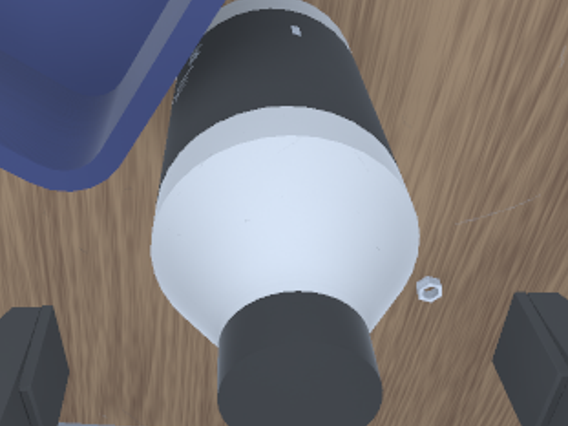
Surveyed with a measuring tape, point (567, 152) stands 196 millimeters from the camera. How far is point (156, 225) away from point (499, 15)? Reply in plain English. Straight line: 109 millimeters.
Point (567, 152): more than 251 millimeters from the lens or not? Nope.
